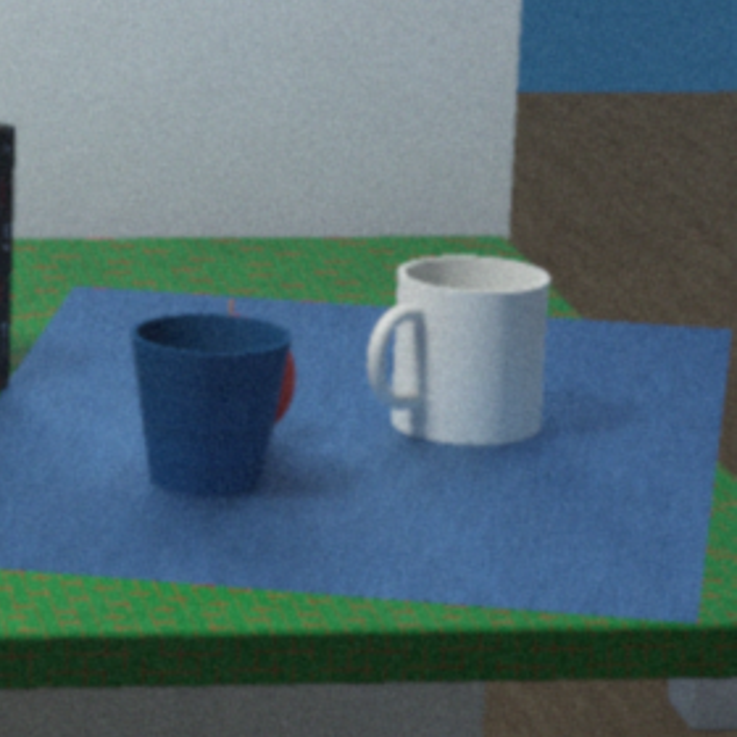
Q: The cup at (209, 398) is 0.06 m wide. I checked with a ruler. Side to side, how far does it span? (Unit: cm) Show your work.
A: Actual size = 6.0 cm (from the question)
No estimate is needed, so the answer is 6.0 cm.
